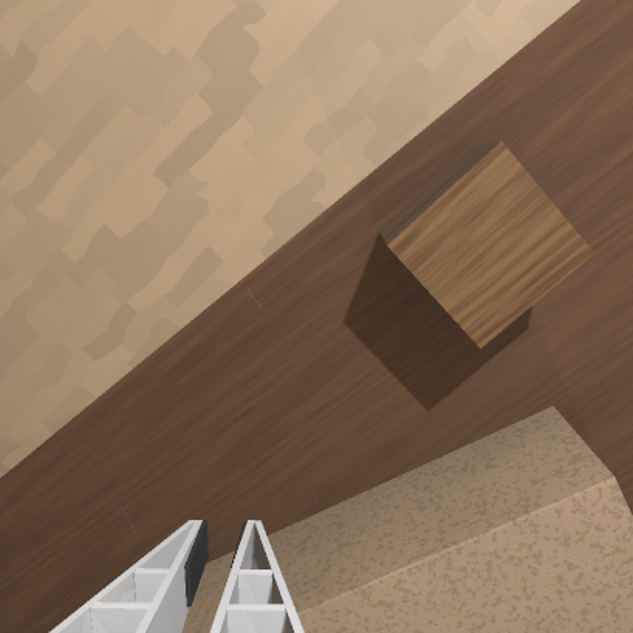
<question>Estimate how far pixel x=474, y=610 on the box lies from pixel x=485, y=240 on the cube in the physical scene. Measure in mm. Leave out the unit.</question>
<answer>150</answer>
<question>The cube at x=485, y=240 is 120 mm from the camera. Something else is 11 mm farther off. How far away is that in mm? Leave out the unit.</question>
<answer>131</answer>
